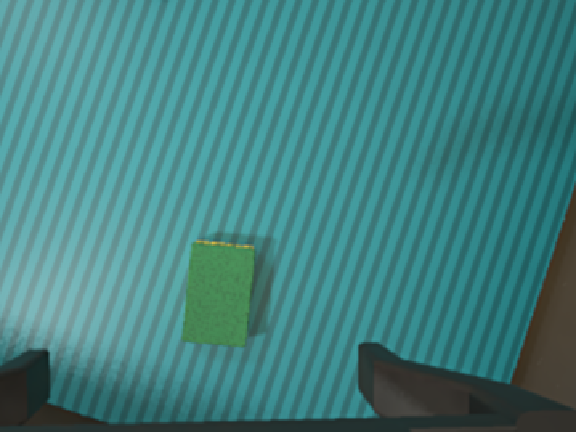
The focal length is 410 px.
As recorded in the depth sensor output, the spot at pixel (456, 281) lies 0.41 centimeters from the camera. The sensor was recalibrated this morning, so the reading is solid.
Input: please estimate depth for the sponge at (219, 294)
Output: Around 37.2 centimeters
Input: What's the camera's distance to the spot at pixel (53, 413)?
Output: Around 46.3 centimeters
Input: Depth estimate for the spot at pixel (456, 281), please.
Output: Roughly 43.1 centimeters. The 0.41 centimeters figure must have the wrong number or unit.
